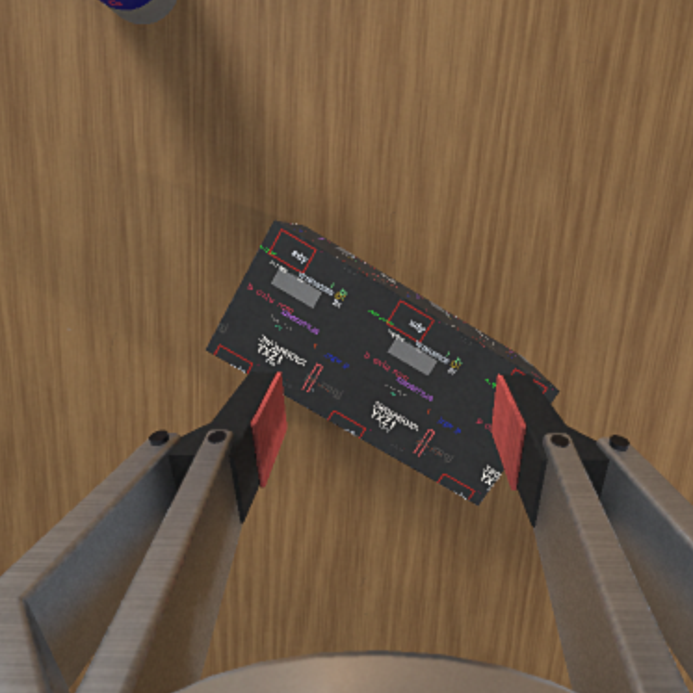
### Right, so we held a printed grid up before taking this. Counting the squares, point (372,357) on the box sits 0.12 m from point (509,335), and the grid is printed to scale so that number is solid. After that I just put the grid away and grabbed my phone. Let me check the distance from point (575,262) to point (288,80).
0.232 m

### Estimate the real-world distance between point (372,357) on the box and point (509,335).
0.12 m

